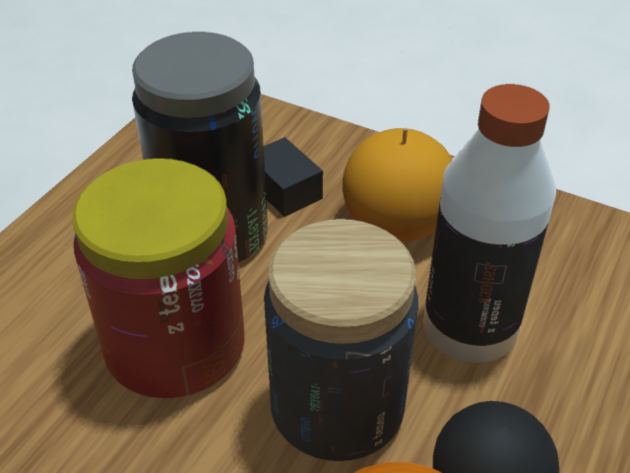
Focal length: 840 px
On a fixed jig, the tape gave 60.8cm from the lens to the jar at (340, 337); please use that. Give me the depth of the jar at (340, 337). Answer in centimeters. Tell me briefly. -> The camera is 60.8cm from the jar at (340, 337).
